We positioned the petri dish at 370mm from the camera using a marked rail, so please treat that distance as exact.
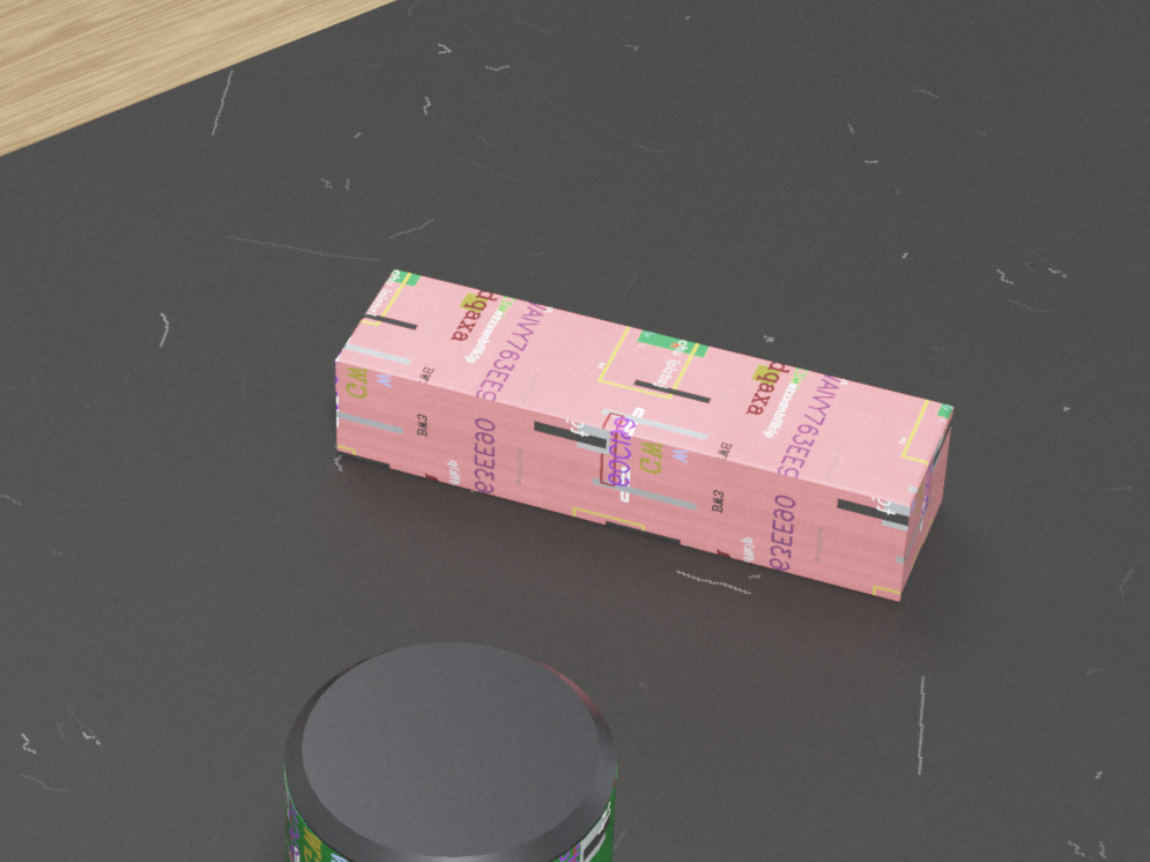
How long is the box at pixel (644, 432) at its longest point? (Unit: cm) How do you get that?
Distance ≈ 100.2 cm
Edge pixels: (343, 351), (937, 507)
Size in pixels = √((937 − 343)² + (507 − 351)²) = 614 px
Focal length ≈ 3570 px
Physical size = distance × size in pixels / focal length = 100.2 × 614 / 3570 = 17.2 cm
